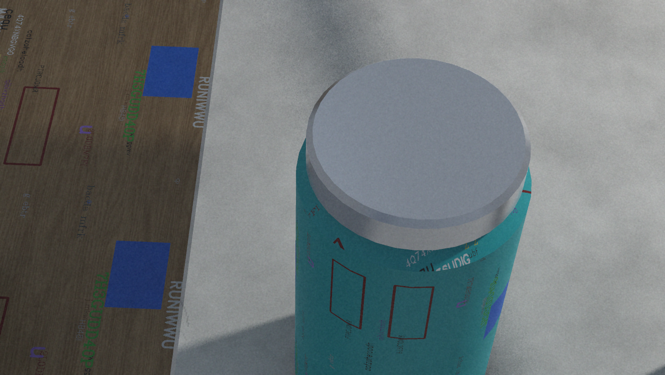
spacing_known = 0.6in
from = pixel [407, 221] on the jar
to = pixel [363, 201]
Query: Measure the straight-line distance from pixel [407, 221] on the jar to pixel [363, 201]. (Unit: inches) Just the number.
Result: 0.6
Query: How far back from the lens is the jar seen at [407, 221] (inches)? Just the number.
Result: 14.4
